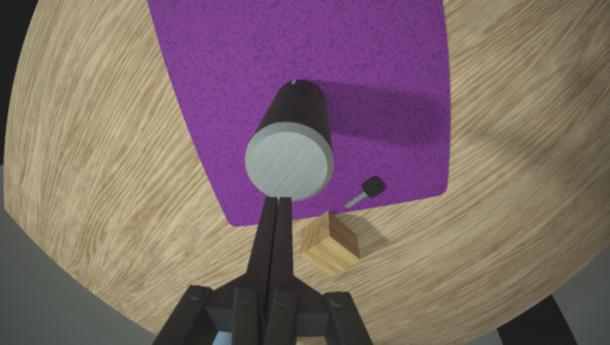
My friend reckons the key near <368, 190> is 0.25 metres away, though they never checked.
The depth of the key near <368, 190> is 0.32 metres.
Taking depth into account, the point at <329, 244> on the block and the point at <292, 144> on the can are 0.19 metres apart.
